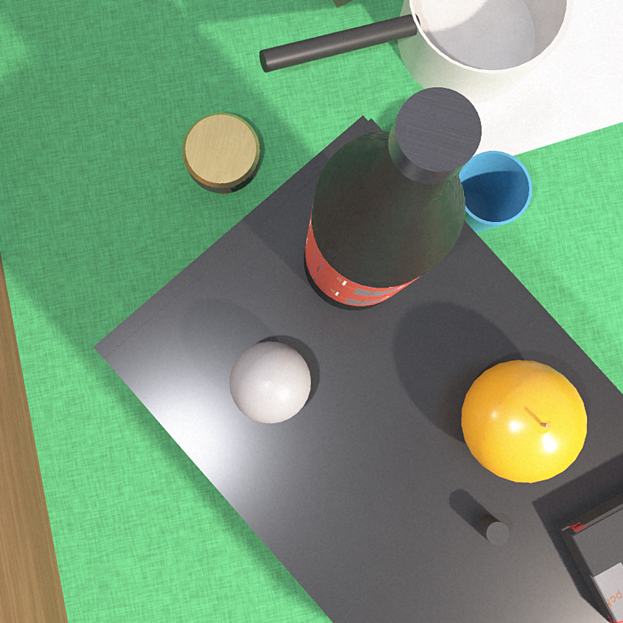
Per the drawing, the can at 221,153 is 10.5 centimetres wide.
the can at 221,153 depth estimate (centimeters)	100.2
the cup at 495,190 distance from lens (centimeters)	100.7
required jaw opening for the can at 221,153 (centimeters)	10.5
